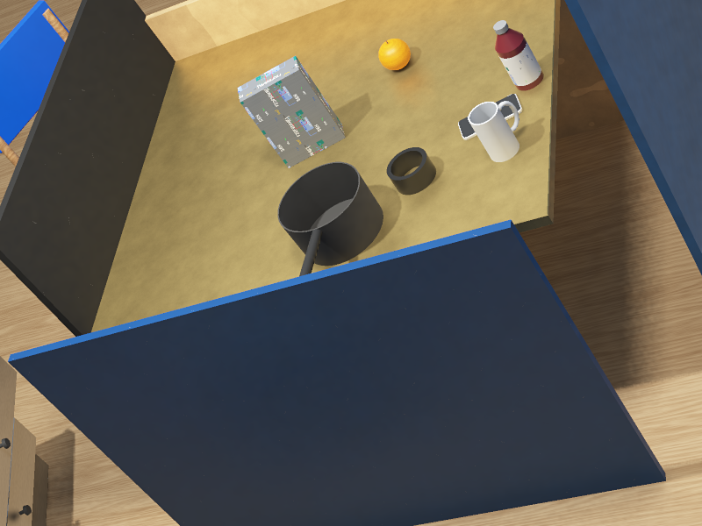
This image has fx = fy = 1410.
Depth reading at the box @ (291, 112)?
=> 3.23 meters
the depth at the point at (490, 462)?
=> 3.09 meters
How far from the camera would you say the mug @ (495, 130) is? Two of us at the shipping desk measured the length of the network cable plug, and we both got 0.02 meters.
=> 2.91 meters
